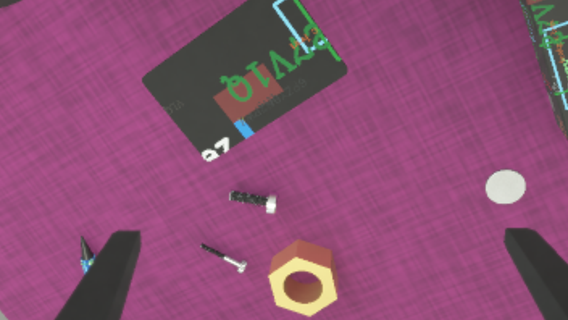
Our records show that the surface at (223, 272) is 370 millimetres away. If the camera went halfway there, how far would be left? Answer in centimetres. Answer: 18.5
